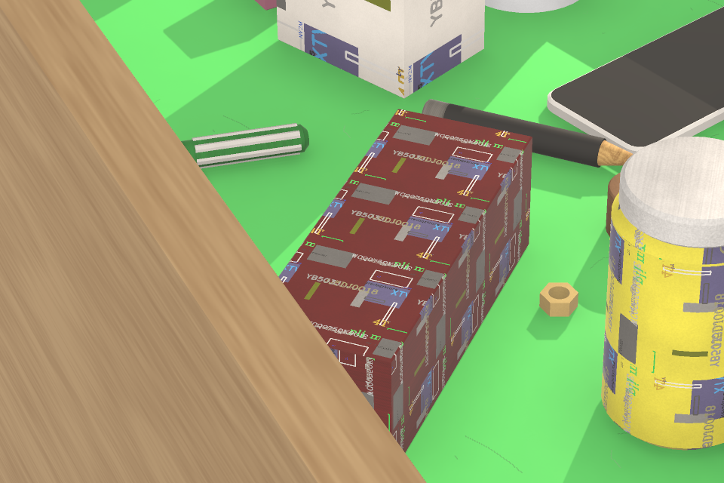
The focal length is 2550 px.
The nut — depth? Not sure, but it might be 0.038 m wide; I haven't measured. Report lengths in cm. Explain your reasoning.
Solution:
Physical size ≈ 1.8 cm
Edges: (539, 299), (578, 299)
Size in pixels = 578 − 539 = 39 px
Depth = focal length × physical size ÷ size in pixels = 2550 × 1.8 ÷ 39 = 117.7 cm
